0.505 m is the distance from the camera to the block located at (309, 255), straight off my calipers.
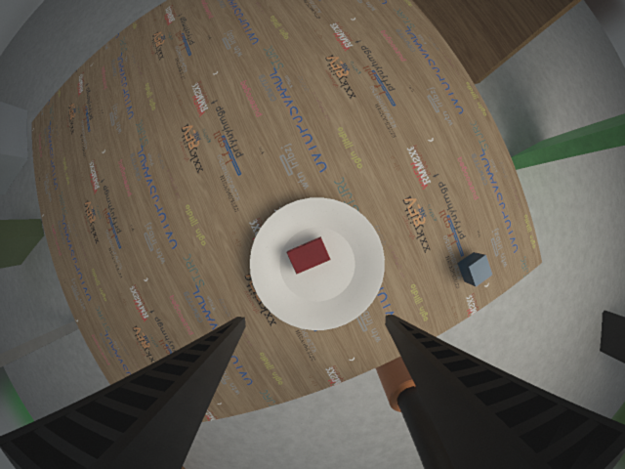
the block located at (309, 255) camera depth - 0.505 m
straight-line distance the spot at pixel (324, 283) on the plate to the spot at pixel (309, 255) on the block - 0.079 m
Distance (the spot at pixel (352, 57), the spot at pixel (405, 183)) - 0.326 m
